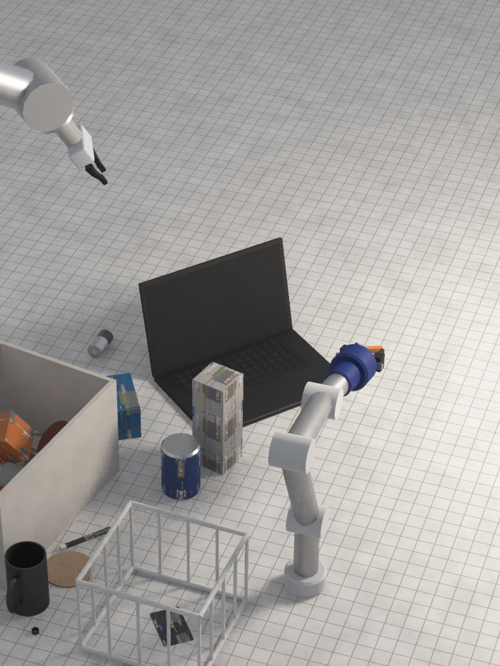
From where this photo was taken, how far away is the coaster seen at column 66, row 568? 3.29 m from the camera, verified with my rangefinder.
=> 3.29 m.
